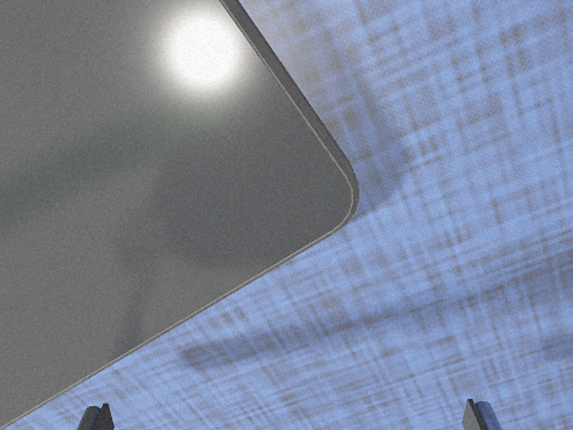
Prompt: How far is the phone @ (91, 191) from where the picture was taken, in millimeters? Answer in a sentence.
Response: Relative to the camera, the phone @ (91, 191) sits at a depth of 96 mm.

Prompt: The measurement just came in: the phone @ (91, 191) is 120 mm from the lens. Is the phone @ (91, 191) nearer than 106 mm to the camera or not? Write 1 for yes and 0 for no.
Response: 0

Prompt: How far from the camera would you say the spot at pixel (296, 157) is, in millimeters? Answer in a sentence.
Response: The camera sees the spot at pixel (296, 157) at a depth of 117 mm.

